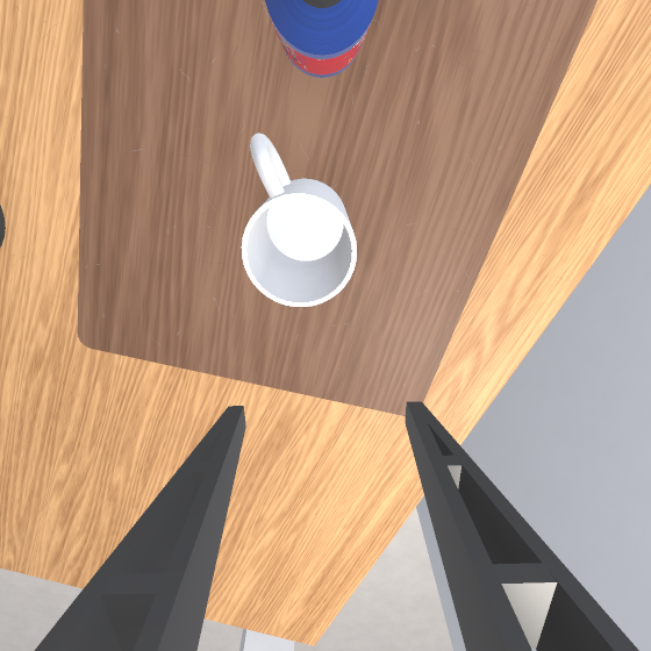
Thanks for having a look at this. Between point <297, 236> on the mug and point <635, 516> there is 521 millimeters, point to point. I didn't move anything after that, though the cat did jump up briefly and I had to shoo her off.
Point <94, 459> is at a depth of 437 millimeters.
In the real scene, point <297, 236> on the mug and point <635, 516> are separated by 521 millimeters, point to point.
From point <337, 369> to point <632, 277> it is 523 millimeters.
